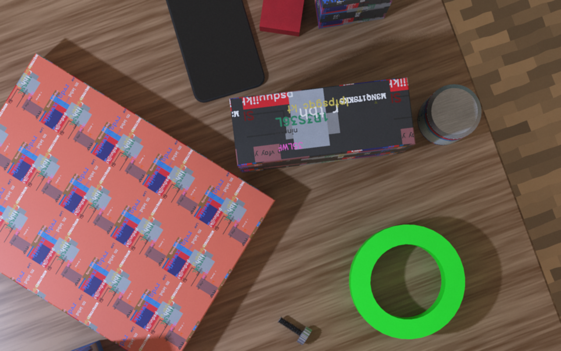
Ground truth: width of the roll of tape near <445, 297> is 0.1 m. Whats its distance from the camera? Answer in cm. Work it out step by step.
True size ≈ 10.0 cm, as given
Opposite edges: (349, 281), (464, 281)
Size in pixels = 464 - 349 = 115 px
Focal length ≈ 1880 px
Distance = focal length · true size / size in pixels = 1880 · 10.0 / 115 = 163.5 cm
